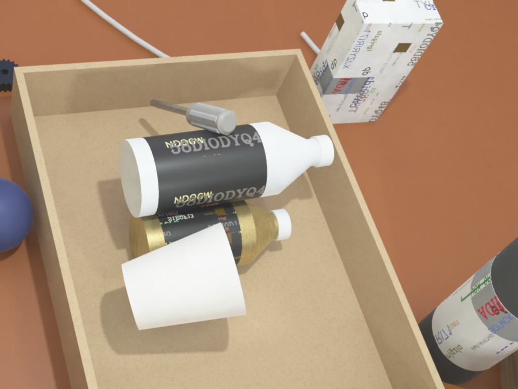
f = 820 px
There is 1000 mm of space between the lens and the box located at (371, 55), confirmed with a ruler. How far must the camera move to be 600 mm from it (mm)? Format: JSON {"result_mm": 400}
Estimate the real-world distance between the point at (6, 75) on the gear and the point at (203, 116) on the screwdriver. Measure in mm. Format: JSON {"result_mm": 274}
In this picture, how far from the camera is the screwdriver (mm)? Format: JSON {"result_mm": 876}
